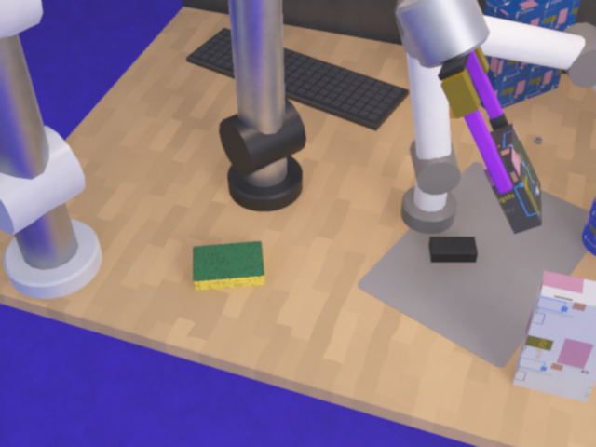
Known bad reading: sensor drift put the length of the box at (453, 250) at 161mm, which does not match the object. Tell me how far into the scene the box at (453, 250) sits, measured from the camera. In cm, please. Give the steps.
True span ~ 7.1 cm
Edge pixels: (429, 249), (477, 249)
Apparent span = 477 - 429 = 48 px
Focal length ~ 790 px
Distance = focal length * true span / apparent span = 790 * 7.1 / 48 = 116.9 cm
